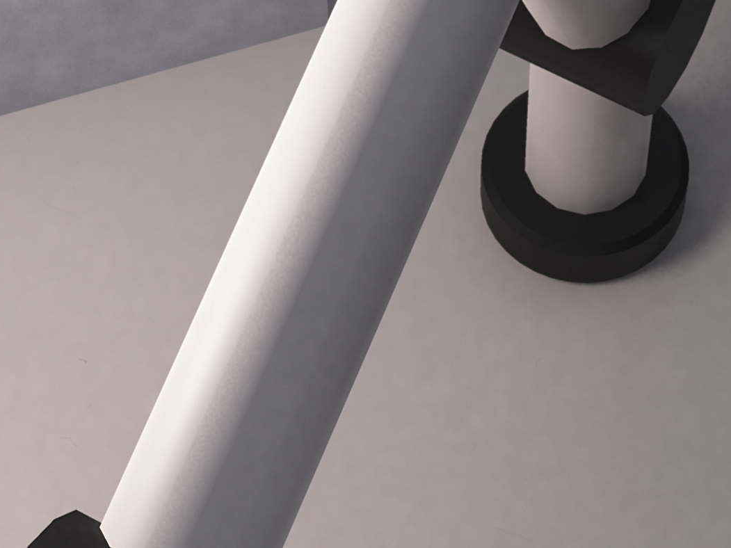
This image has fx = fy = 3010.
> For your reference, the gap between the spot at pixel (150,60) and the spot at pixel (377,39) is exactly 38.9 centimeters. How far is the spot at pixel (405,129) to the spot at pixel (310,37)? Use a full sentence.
The Euclidean distance from the spot at pixel (405,129) to the spot at pixel (310,37) measures 40.3 centimeters.
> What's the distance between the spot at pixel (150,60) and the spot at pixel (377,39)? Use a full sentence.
Measured in 3D, the distance from the spot at pixel (150,60) to the spot at pixel (377,39) is 38.9 centimeters.
